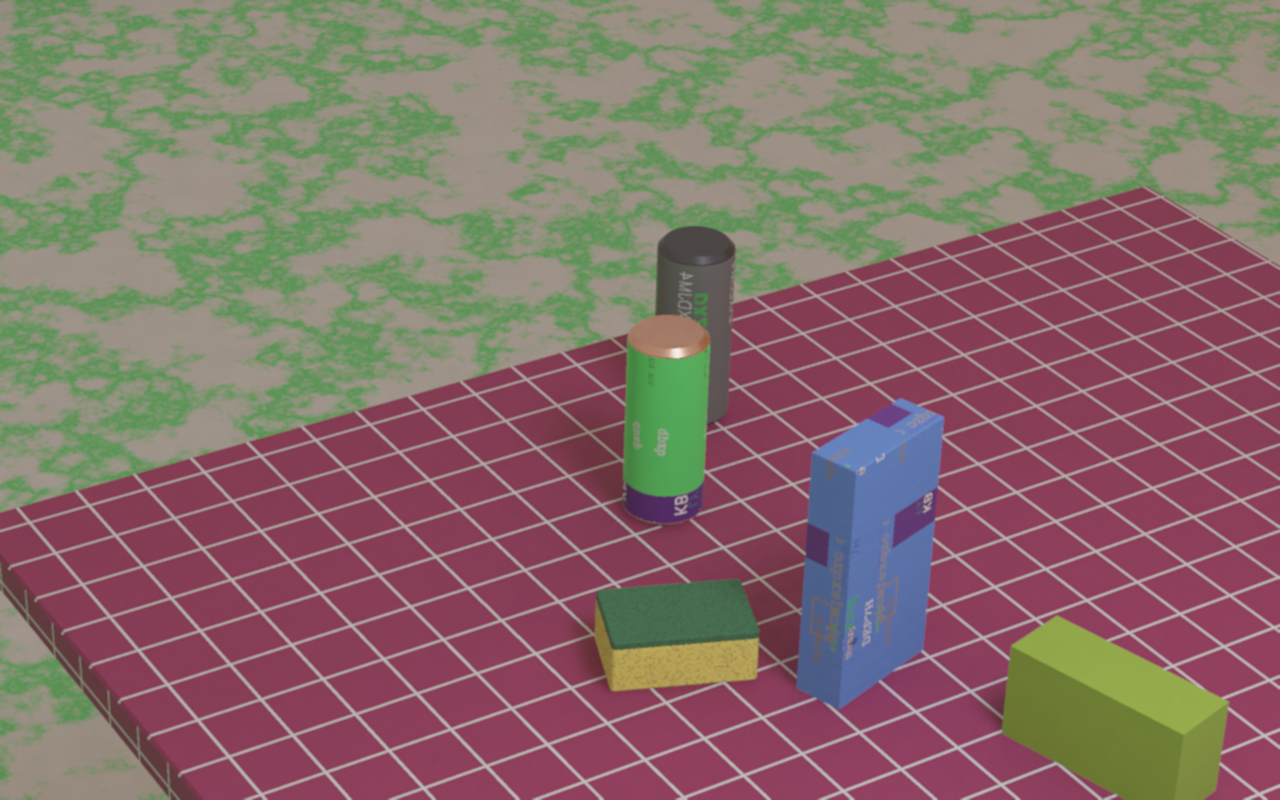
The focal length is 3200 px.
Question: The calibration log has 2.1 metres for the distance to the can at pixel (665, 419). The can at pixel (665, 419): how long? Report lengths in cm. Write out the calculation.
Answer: Distance = 210.0 cm (your figure)
Opposite edges: (663, 525), (669, 315)
Apparent size = √((669 − 663)² + (525 − 315)²) = 210 px
Physical size = distance × apparent size ÷ focal length = 210.0 × 210 ÷ 3200 = 13.8 cm
